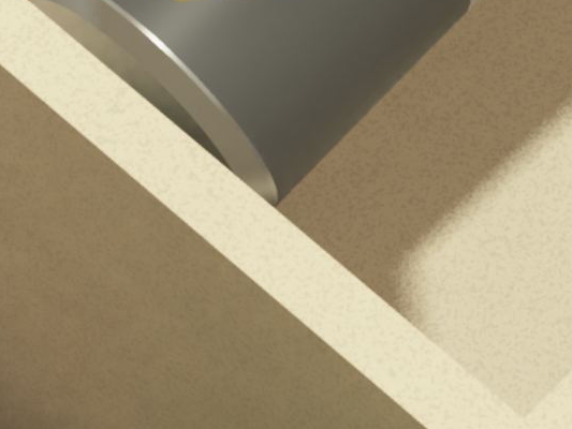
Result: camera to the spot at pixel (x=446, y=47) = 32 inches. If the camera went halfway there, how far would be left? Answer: 16 inches
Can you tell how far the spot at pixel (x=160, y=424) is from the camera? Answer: 28.1 inches
